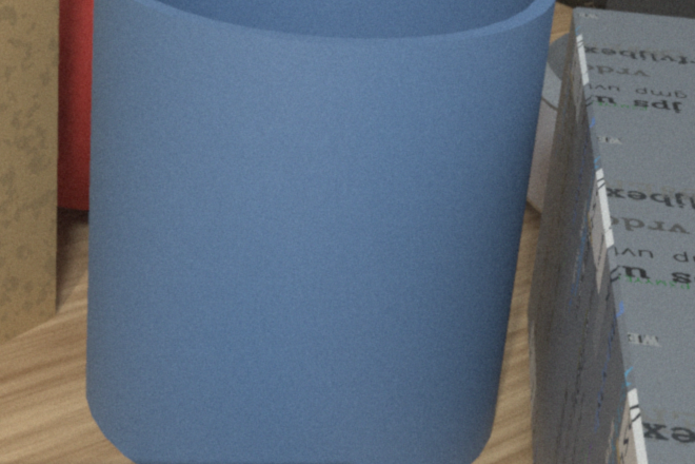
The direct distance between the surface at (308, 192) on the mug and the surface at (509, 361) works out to 9.3 centimetres.
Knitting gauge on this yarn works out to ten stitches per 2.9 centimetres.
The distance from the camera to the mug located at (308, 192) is 24.1 centimetres.
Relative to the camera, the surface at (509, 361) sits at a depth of 32 centimetres.
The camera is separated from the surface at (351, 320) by 25.2 centimetres.
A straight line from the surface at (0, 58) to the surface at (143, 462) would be 7.7 centimetres long.
